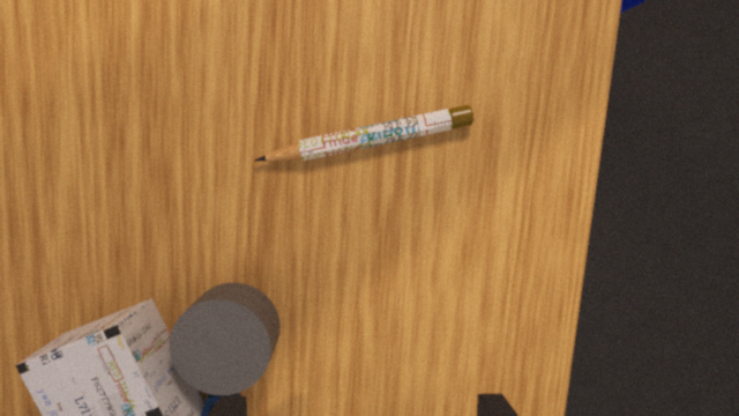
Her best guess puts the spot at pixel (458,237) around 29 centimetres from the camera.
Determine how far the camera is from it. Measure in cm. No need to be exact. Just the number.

26

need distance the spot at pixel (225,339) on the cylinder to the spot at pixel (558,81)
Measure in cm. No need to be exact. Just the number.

21

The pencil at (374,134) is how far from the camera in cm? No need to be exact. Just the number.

24

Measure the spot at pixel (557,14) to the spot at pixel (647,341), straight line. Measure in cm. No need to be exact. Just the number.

117

